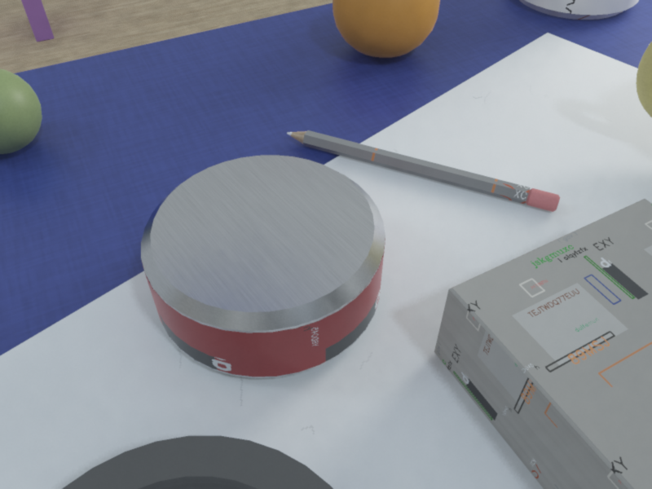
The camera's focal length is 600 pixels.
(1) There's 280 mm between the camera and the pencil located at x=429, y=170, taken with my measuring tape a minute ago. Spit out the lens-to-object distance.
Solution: 280 mm
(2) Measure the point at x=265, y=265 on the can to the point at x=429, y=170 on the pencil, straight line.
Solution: 114 mm
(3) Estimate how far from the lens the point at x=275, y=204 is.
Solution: 219 mm
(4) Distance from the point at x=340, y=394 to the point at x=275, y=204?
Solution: 71 mm
